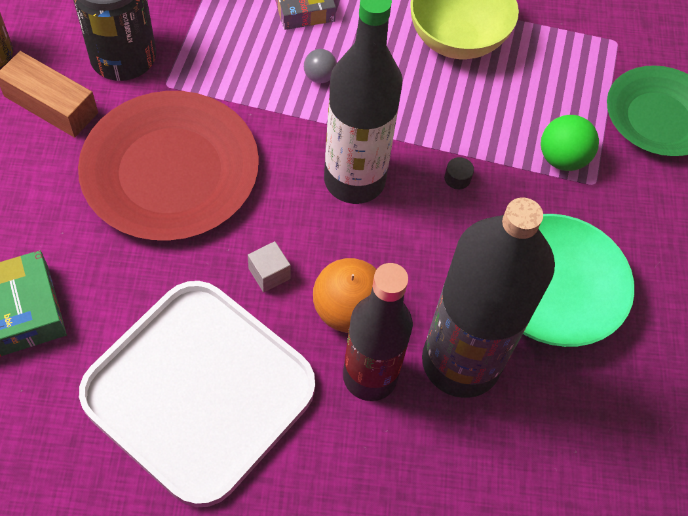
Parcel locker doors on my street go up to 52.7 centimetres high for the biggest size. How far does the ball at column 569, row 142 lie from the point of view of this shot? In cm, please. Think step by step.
Real span ~ 6.6 cm
Endpoints: (540, 142), (598, 142)
Span in the image = 598 - 540 = 58 px
Focal length ~ 950 px
Distance = focal length * real span / span in the image = 950 * 6.6 / 58 = 108.1 cm
